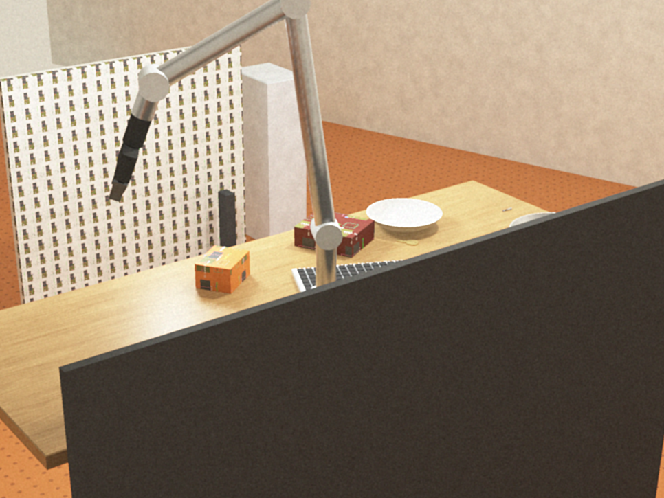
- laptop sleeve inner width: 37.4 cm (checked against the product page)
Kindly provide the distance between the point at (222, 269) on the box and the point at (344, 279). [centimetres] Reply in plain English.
The segment joining the point at (222, 269) on the box and the point at (344, 279) has a length of 52cm.

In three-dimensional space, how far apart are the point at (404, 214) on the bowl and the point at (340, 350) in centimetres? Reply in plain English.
As the crow flies, the point at (404, 214) on the bowl to the point at (340, 350) is 91cm.

